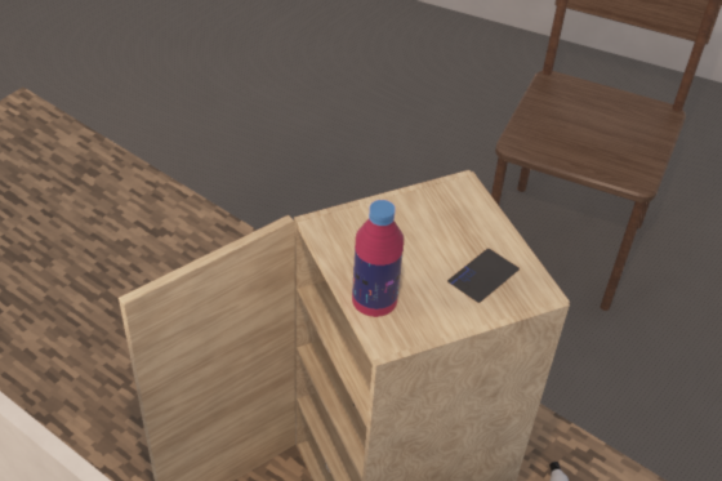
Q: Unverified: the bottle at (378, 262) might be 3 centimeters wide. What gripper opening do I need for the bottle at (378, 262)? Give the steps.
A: Depth: about 123.5 cm
Endpoints: (354, 256), (401, 261)
Size in pixels = sqrt((401 - 354)^2 + (261 - 256)^2) = 47 px
Focal length: about 1040 px
Real size = depth * size in pixels / focal length = 123.5 * 47 / 1040 = 5.6 cm
